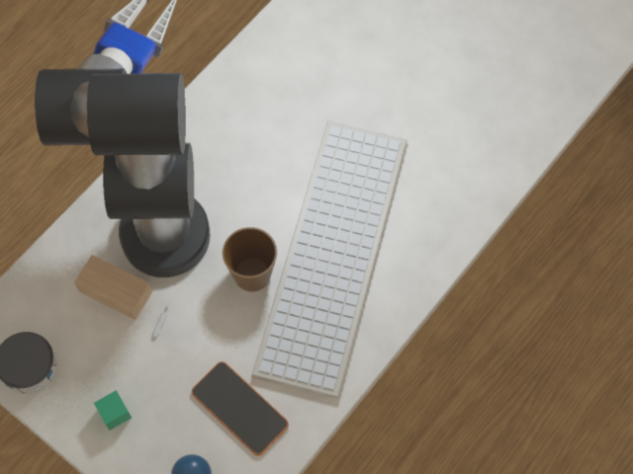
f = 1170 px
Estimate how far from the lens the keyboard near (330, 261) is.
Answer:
Approximately 5.8ft
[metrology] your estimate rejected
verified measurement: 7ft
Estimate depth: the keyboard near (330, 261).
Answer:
7ft
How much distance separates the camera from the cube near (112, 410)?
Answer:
Approximately 6.6ft
